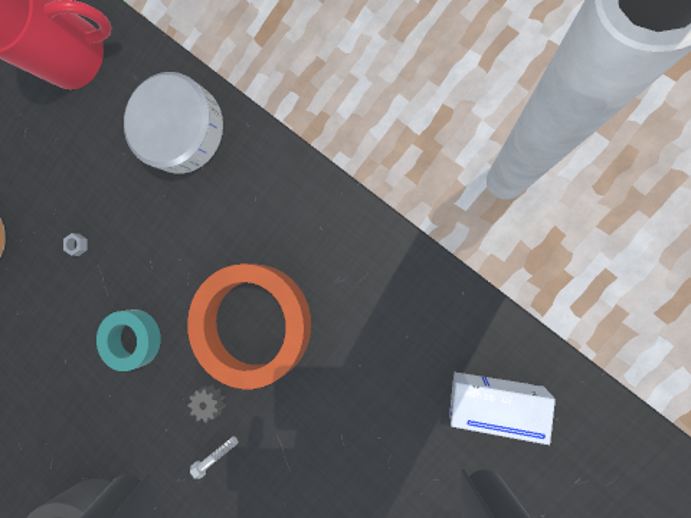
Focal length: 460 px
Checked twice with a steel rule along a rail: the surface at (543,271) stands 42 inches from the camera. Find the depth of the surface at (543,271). 42 inches
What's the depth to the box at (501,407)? 13 inches
